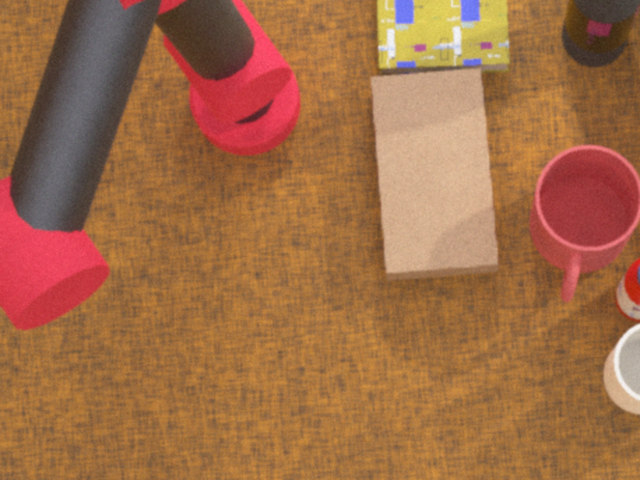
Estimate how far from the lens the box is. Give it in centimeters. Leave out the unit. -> 135
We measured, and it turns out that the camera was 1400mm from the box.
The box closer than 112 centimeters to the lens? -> no
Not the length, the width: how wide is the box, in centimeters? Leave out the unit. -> 10
